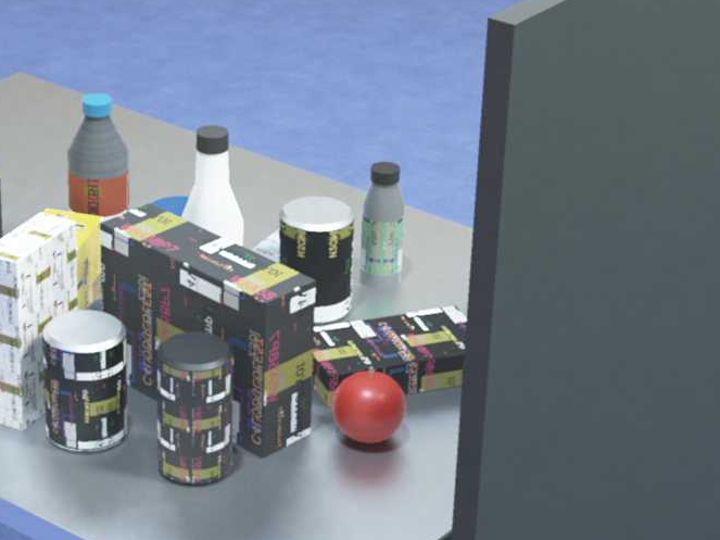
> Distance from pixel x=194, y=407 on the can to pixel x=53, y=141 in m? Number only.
0.77
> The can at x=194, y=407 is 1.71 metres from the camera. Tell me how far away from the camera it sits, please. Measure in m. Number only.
1.71
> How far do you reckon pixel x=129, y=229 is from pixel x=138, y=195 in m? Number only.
0.41
